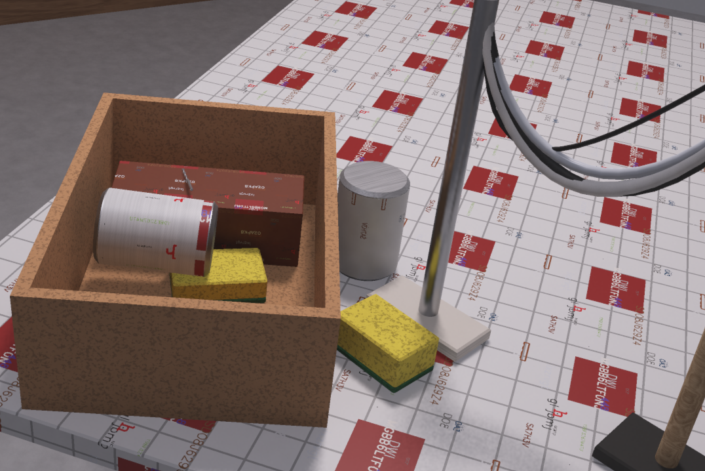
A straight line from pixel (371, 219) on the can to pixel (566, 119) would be 56.7 centimetres long.
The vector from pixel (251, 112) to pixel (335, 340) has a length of 38 centimetres.
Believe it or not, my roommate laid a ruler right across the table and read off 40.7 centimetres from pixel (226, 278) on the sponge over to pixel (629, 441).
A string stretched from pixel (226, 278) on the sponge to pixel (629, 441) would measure 40.7 centimetres.
